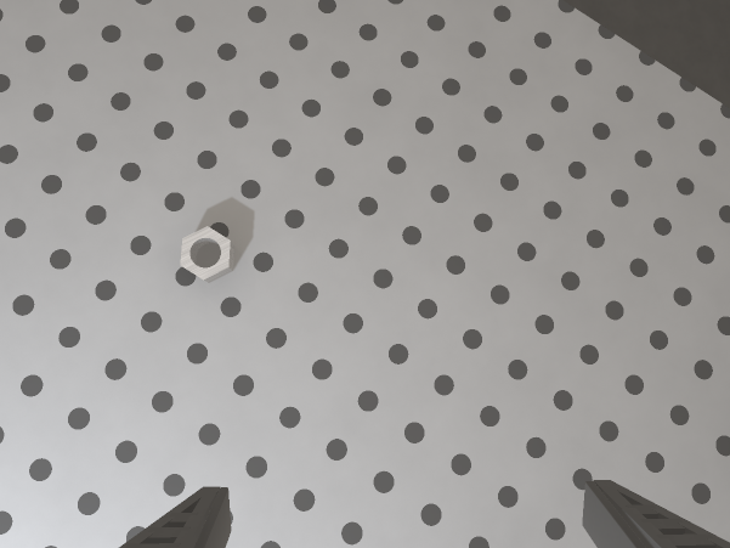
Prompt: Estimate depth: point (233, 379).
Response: about 40.7 cm

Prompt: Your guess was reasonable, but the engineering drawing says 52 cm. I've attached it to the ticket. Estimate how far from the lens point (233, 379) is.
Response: 52 cm

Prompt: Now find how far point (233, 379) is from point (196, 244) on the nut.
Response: about 14.7 cm

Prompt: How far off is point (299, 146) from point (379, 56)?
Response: about 14.7 cm

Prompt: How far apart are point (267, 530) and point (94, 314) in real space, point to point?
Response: about 28.6 cm

